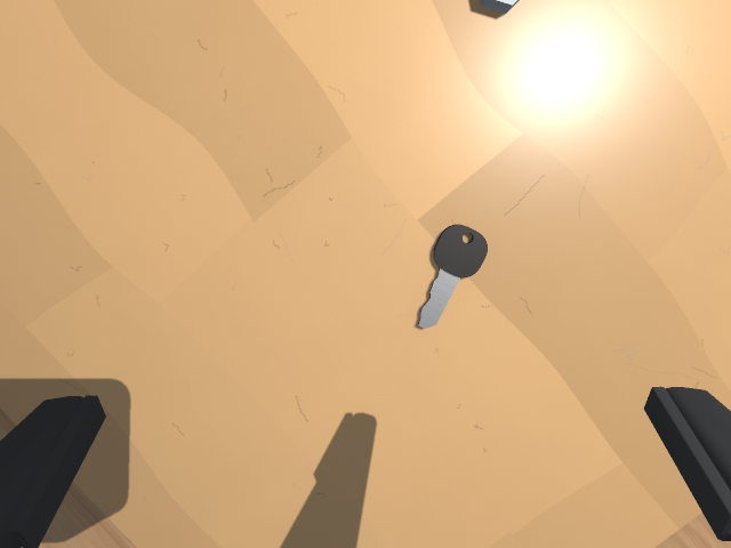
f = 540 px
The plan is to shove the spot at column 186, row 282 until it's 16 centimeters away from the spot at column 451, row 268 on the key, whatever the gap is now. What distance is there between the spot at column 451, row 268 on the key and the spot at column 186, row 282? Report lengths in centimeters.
About 9.8 centimeters
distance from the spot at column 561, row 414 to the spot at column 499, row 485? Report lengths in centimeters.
About 3.7 centimeters
